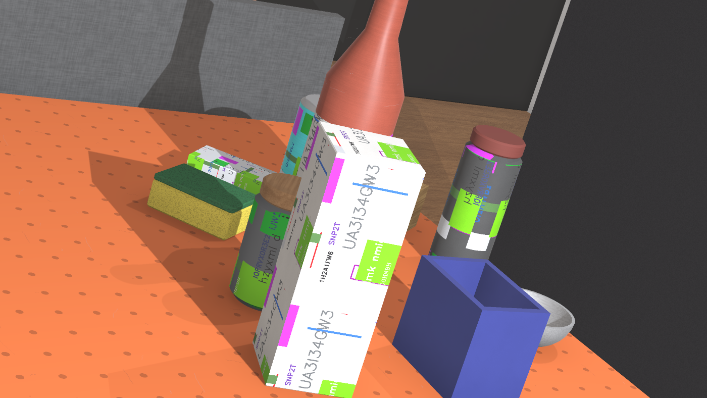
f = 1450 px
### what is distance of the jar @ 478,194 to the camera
1.451 meters

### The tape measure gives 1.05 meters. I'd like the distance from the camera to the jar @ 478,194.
1.05 meters

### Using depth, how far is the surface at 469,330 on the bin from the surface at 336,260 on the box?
0.107 meters

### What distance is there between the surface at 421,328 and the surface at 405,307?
0.022 meters

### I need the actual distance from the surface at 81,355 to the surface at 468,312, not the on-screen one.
0.229 meters

